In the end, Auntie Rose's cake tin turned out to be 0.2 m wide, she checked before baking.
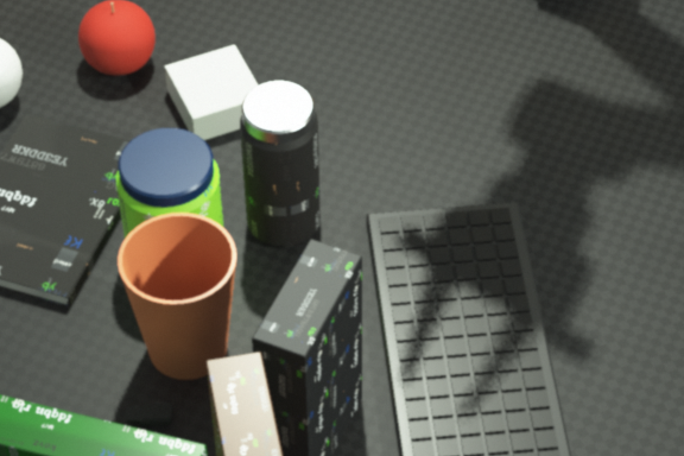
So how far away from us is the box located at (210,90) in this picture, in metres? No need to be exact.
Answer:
Roughly 1.6 m.
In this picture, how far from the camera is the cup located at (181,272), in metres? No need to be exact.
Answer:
Roughly 1.5 m.
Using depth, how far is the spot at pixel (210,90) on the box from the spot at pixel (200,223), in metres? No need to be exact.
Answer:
Roughly 0.2 m.
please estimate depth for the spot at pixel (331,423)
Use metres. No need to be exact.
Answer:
Roughly 1.4 m.
